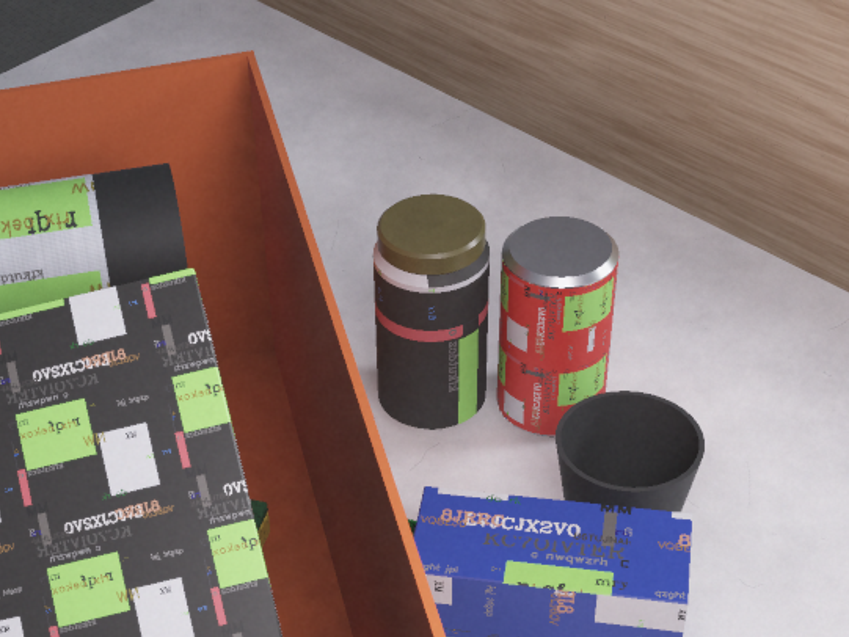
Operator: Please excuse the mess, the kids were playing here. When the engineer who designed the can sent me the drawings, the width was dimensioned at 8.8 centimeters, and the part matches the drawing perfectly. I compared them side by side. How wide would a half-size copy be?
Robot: 4.4 centimeters
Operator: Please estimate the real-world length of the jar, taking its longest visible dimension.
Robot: 19.7 centimeters
